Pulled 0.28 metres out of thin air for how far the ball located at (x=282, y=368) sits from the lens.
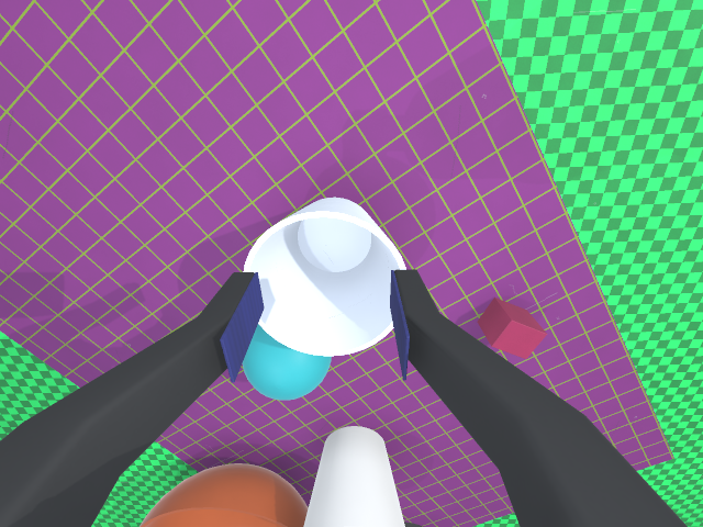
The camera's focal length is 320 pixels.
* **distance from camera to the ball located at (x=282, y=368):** 0.213 metres
